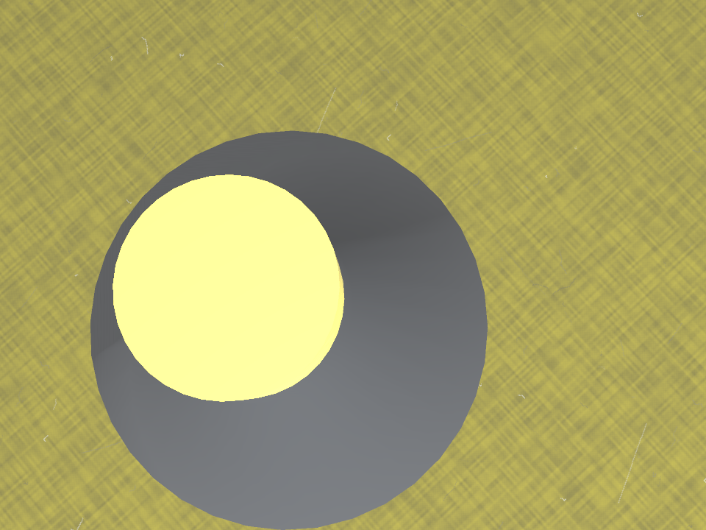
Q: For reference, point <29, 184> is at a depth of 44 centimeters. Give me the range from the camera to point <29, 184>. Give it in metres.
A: 0.44
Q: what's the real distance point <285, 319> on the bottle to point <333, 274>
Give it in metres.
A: 0.009
